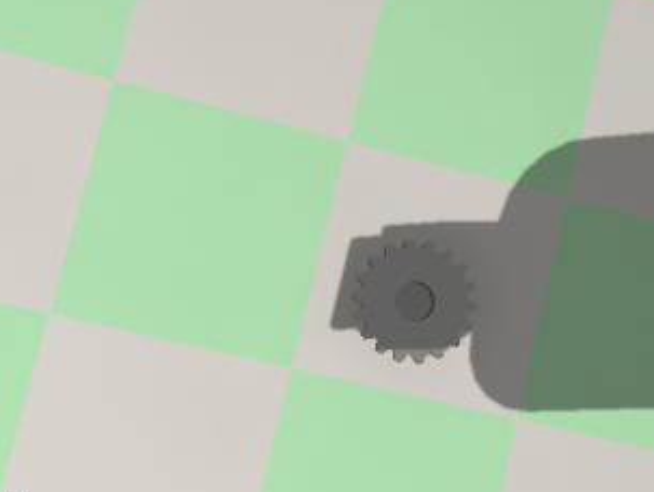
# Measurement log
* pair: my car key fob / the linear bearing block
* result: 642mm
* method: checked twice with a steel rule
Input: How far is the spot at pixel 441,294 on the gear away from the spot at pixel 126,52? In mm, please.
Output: roughly 95mm
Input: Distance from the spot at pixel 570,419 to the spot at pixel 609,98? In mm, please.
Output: roughly 83mm
